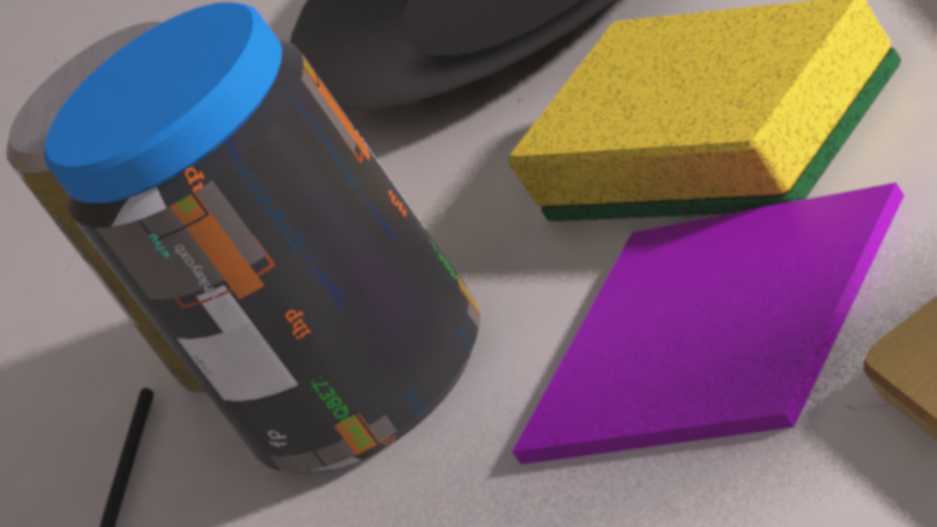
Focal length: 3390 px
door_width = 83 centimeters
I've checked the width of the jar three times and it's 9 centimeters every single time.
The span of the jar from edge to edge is 9 centimeters.
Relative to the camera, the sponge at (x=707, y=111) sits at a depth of 111 centimeters.
